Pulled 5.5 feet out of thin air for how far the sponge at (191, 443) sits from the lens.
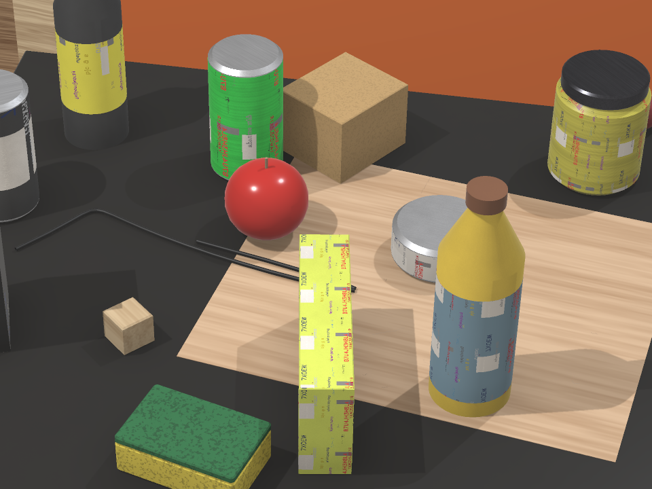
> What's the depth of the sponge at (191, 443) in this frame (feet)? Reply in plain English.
Looks like 4.4 feet.
